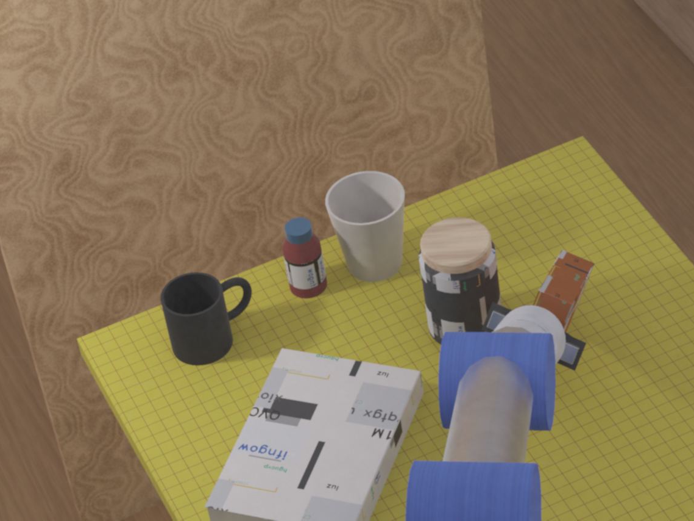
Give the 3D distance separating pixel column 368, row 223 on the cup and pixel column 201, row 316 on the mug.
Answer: 0.21 meters
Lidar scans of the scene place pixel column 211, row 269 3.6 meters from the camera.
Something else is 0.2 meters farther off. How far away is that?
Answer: 3.8 meters
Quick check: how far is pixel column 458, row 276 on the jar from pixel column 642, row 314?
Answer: 0.25 meters
